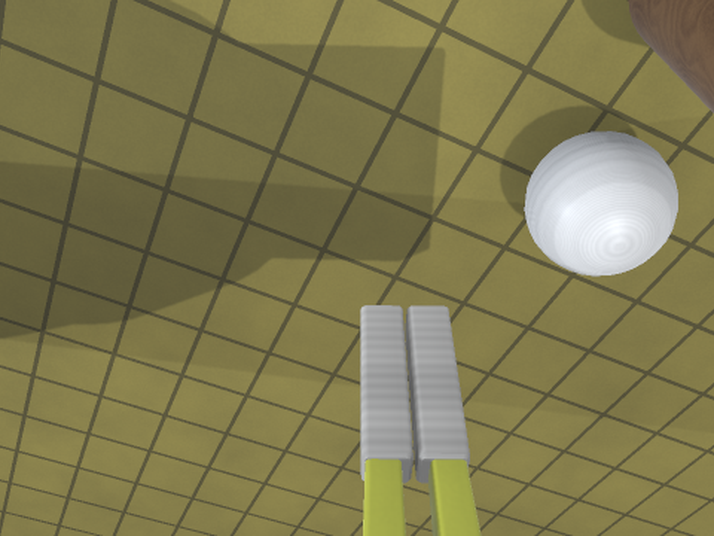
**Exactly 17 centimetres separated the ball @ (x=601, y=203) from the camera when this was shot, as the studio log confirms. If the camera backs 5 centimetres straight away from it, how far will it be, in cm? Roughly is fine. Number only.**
22

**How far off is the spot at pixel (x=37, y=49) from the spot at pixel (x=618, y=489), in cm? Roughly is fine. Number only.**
30

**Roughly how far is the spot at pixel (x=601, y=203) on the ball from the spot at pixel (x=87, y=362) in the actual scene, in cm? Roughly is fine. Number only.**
21

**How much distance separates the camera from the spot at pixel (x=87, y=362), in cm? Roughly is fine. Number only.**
27

